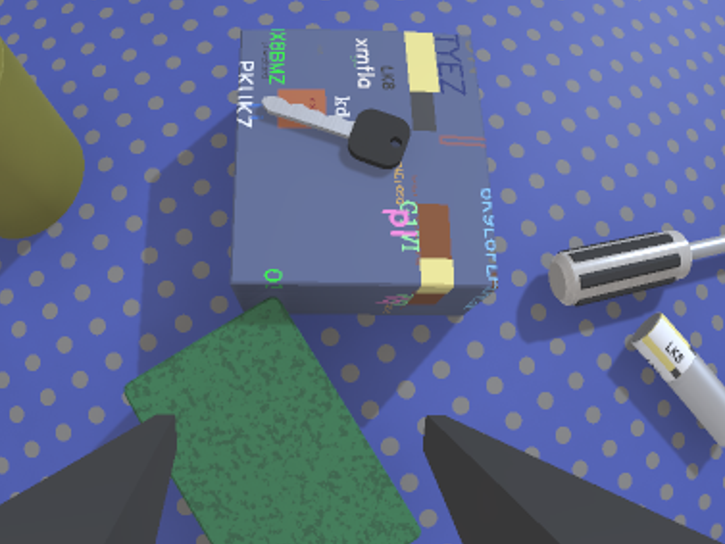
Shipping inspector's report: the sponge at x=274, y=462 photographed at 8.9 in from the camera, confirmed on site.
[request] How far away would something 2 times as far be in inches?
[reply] Going by the figure you gave, it's 17.8 in.
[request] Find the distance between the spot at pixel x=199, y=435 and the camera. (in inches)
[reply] It's 8.9 in away.
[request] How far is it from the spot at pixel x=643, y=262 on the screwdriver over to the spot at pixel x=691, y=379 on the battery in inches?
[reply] 2.4 in
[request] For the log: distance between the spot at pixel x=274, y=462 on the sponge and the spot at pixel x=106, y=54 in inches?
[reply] It comes to 9.5 in.
